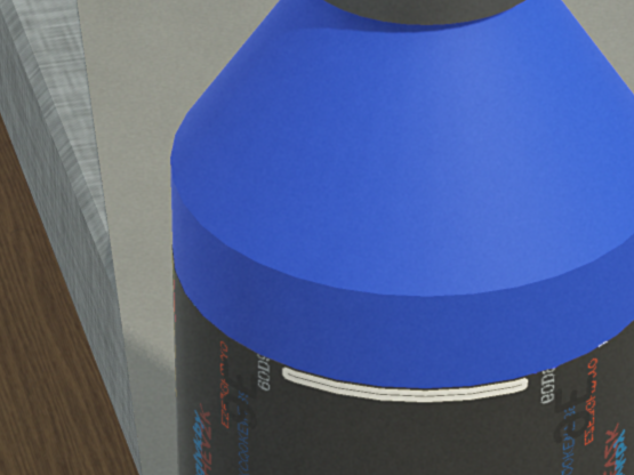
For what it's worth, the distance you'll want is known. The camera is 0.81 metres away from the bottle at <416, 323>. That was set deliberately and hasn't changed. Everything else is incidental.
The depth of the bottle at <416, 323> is 0.81 metres.
